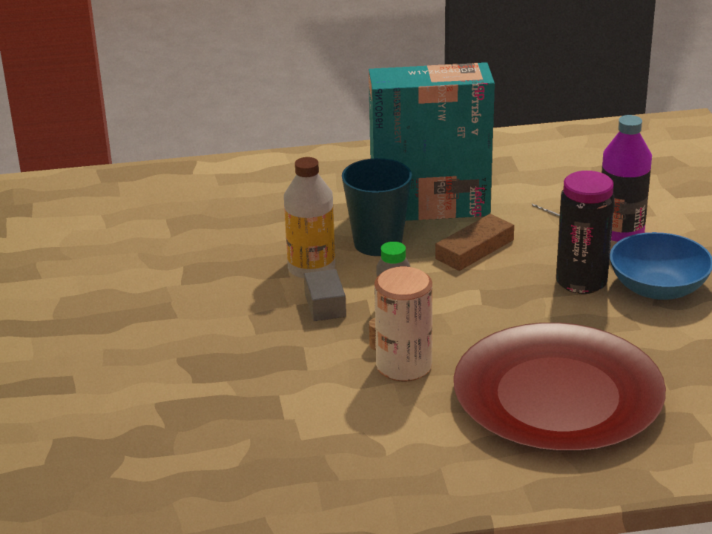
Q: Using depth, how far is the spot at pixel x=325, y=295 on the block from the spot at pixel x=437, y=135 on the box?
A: Close to 0.29 meters.
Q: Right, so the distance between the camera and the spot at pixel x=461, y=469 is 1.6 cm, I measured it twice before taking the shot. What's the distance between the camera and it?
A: Roughly 1.56 meters. The 1.6 cm figure must have the wrong number or unit.
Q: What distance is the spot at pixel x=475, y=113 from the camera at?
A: Close to 1.92 meters.
